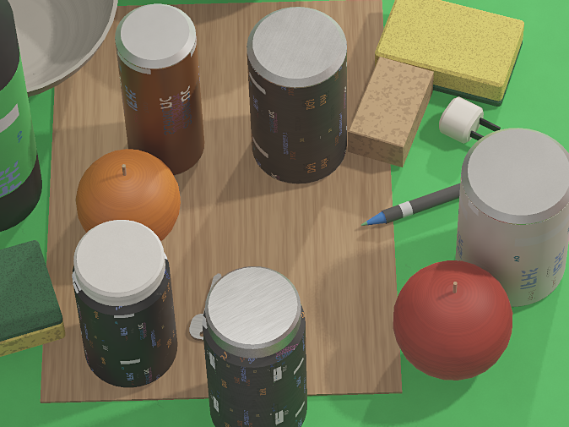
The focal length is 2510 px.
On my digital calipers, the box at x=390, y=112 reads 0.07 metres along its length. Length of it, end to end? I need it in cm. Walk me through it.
True size = 7.0 cm (from the question)
There's nothing to calculate: the length is 7.0 cm.
